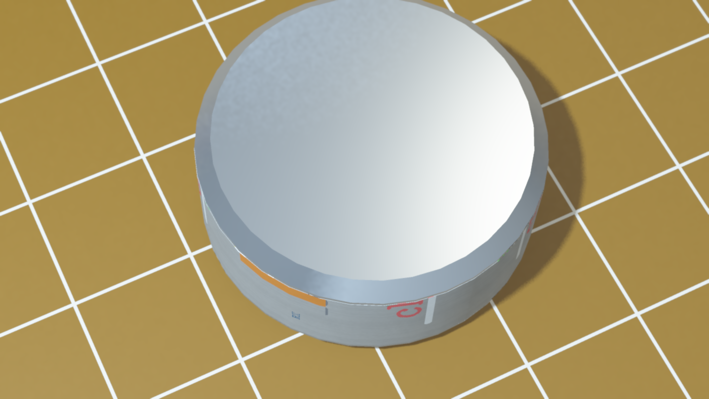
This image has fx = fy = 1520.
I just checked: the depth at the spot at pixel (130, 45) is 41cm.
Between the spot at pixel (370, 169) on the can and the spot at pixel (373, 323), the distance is 3.6cm.
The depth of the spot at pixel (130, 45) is 41cm.
